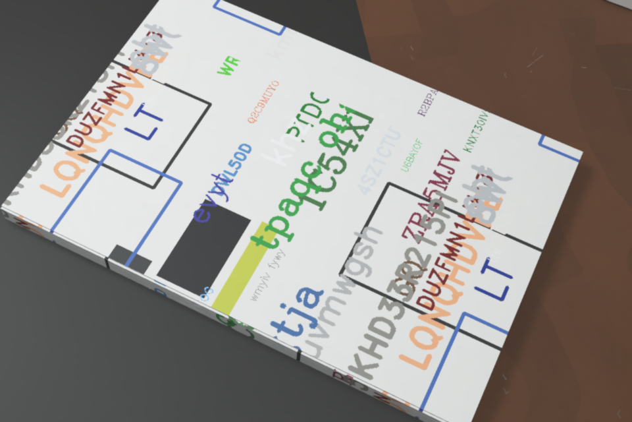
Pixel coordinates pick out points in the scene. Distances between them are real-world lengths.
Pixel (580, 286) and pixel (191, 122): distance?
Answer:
~8.2 in
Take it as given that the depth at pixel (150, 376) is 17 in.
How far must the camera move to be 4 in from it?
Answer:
13 in
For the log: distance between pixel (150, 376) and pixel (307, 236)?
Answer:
~3.9 in
